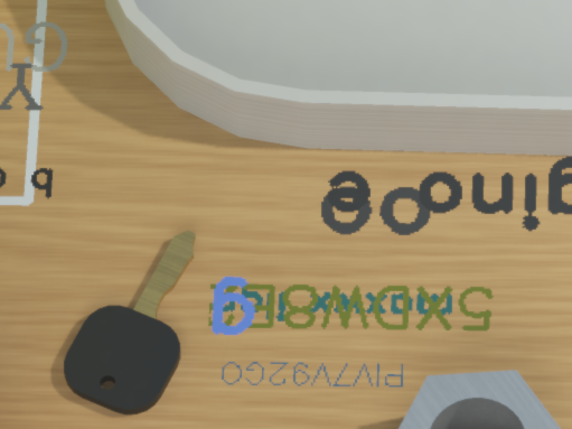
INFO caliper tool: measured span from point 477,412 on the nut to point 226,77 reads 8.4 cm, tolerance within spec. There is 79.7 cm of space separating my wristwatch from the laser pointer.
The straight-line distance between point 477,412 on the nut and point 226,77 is 8.4 cm.
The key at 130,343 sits 89.5 cm from the camera.
